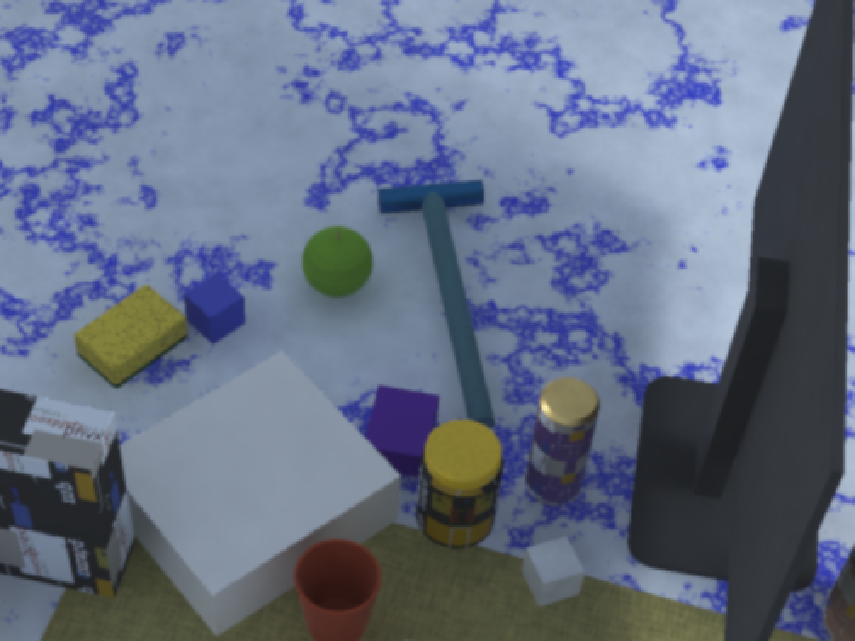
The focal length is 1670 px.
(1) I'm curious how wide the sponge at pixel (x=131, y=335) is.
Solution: Measured across, the sponge at pixel (x=131, y=335) comes to 7 cm.
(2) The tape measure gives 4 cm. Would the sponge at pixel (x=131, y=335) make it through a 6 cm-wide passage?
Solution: Yes
